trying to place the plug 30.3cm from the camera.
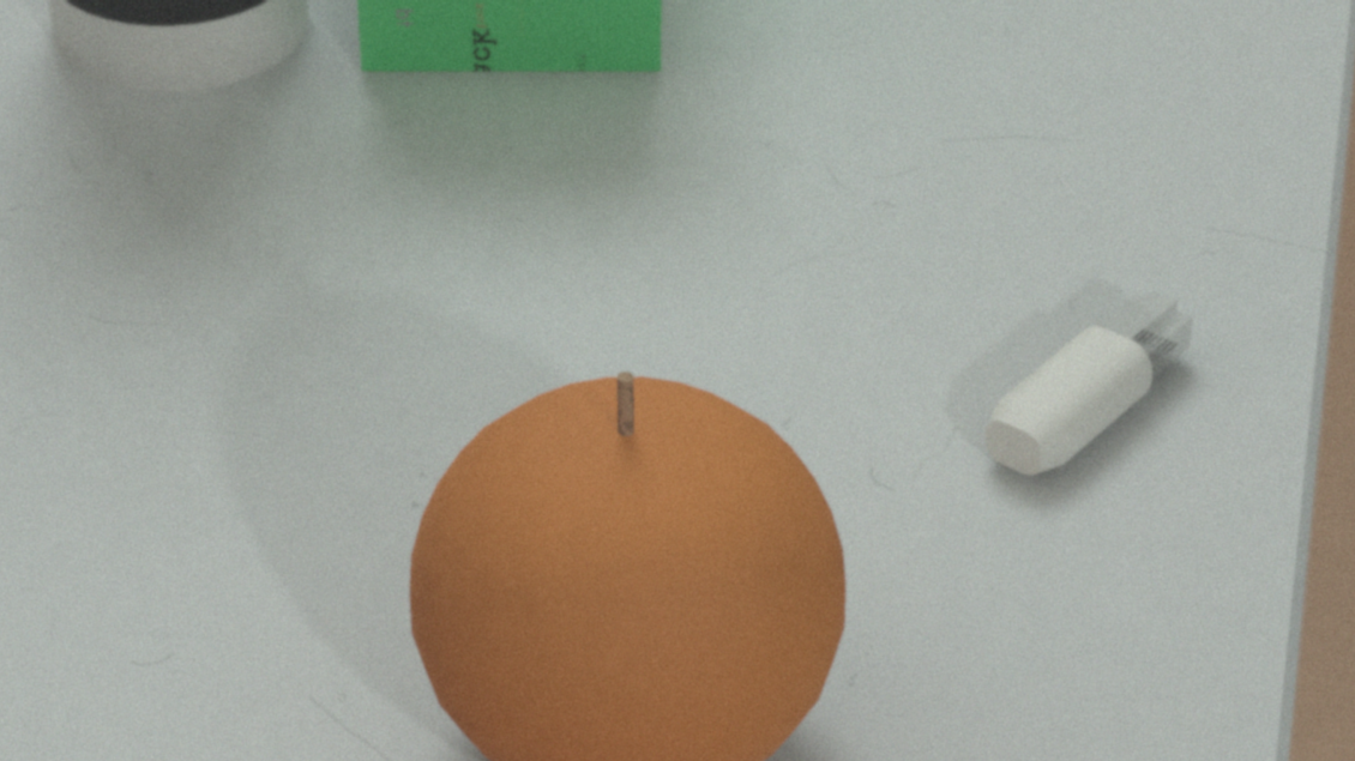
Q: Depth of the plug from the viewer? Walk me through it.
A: Actual size ≈ 1.5 cm
Edge pixels: (1060, 351), (1117, 416)
Apparent size = √((1117 - 1060)² + (416 - 351)²) = 86 px
Focal length ≈ 4140 px
Depth = focal length · actual size / apparent size = 4140 · 1.5 / 86 = 72.2 cm
